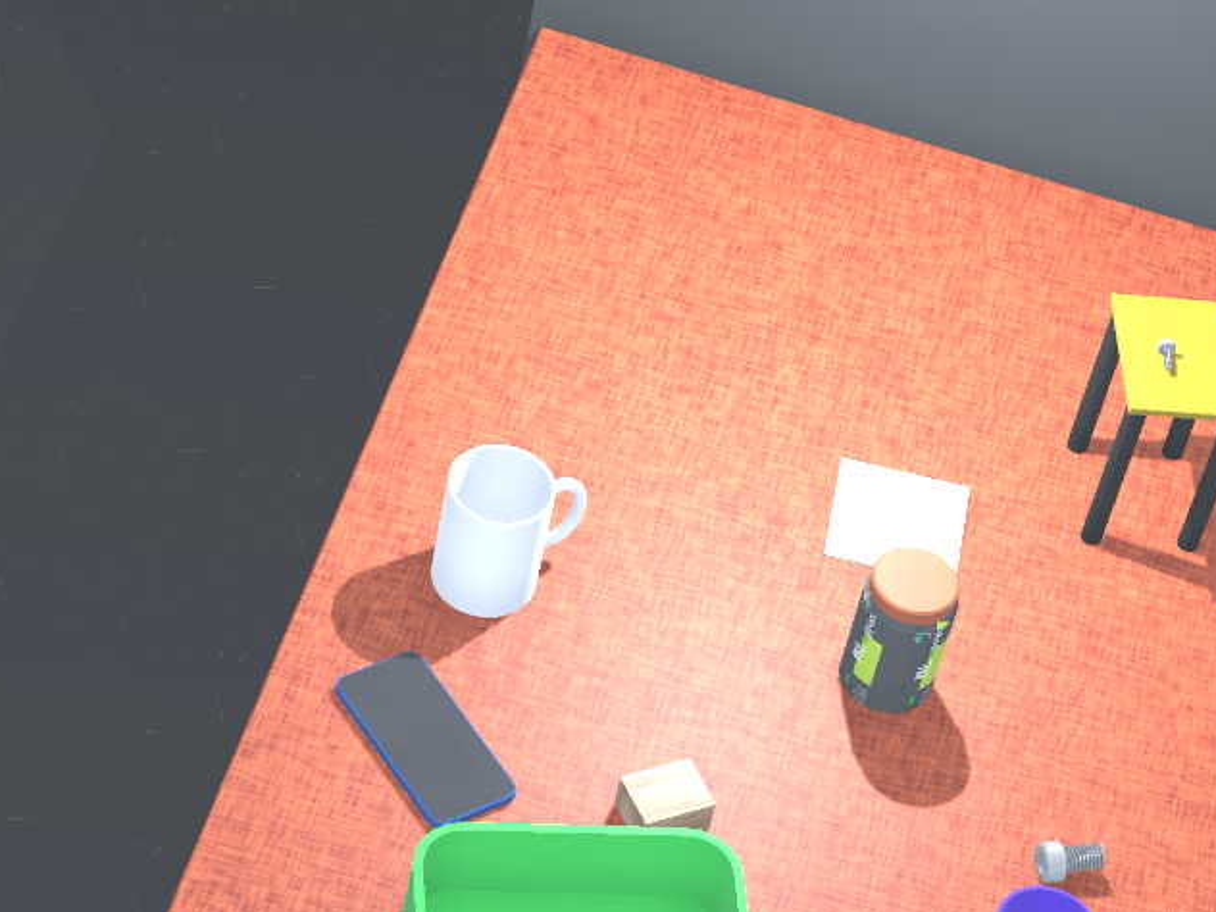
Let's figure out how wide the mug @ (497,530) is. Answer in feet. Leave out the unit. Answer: 0.3
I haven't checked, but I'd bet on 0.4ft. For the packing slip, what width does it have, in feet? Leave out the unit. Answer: 0.3
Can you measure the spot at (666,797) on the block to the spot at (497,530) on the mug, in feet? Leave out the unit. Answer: 0.8
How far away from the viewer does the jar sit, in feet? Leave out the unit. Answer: 10.6
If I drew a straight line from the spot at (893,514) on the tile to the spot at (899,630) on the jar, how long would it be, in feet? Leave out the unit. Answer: 0.7
